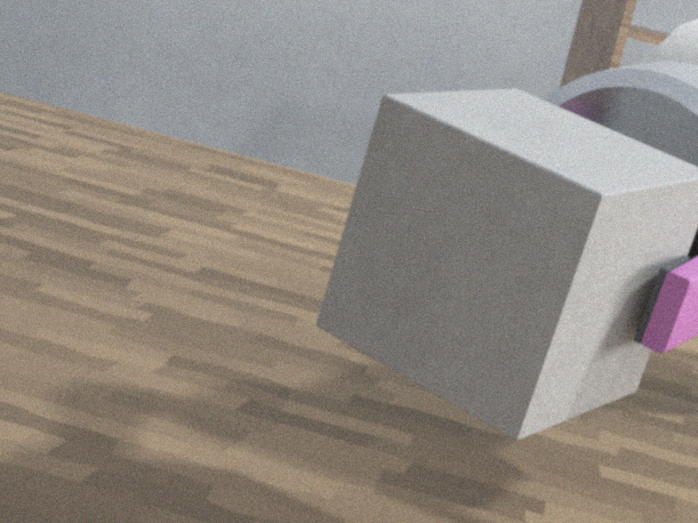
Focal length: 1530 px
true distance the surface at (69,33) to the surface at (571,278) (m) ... 3.66
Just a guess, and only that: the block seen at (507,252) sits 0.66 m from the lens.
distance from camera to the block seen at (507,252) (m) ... 0.32
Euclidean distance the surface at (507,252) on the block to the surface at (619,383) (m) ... 0.06
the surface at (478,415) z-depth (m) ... 0.33
